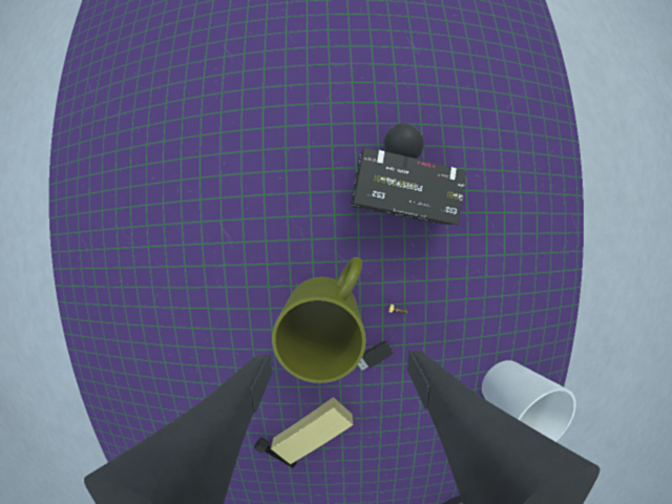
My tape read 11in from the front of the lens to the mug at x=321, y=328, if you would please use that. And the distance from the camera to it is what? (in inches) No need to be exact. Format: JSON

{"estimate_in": 11}

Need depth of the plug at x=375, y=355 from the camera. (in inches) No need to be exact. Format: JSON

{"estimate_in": 11}

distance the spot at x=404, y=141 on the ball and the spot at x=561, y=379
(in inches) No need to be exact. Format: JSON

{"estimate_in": 13}

